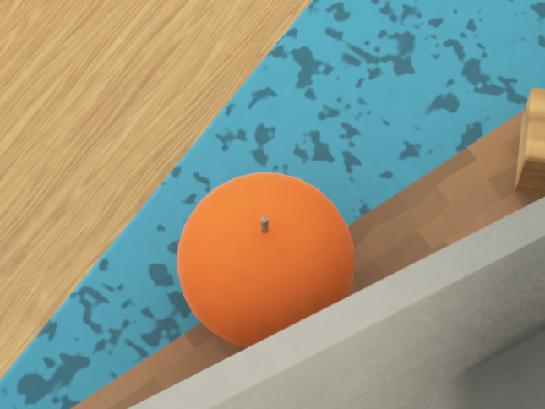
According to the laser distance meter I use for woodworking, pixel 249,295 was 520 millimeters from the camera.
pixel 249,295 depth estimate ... 520 millimeters
